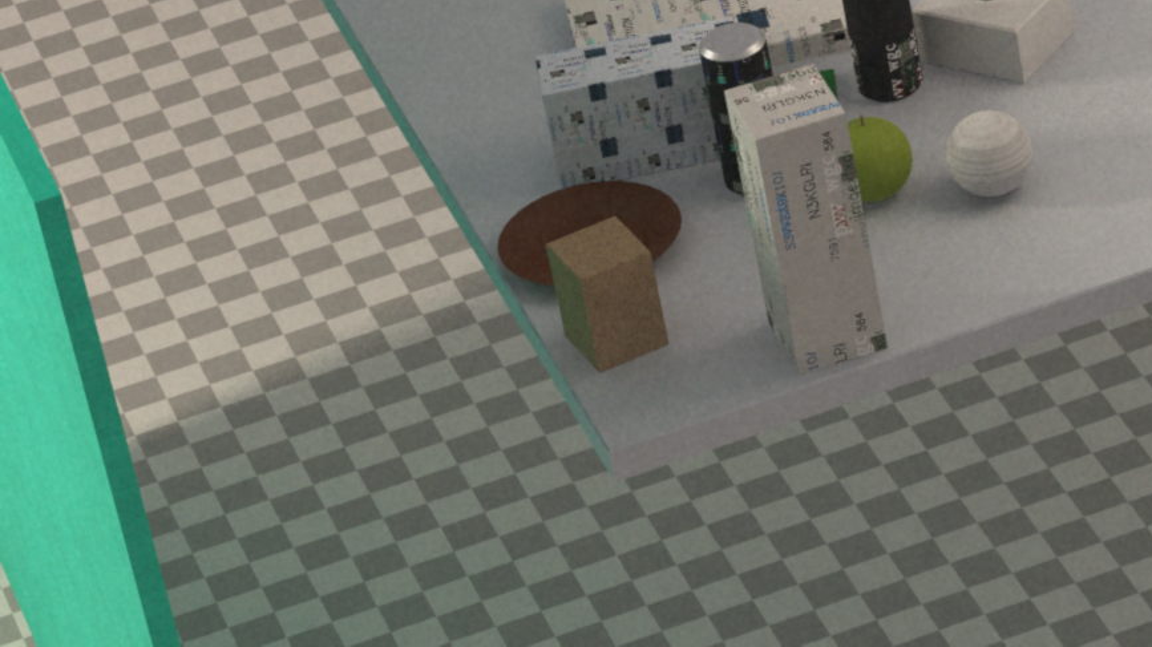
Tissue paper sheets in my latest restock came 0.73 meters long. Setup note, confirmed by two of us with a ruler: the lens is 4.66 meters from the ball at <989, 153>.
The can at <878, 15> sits 4.79 meters from the camera.
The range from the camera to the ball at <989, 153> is 4.66 meters.
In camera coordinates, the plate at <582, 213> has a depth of 4.76 meters.
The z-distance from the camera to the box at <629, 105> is 4.77 meters.
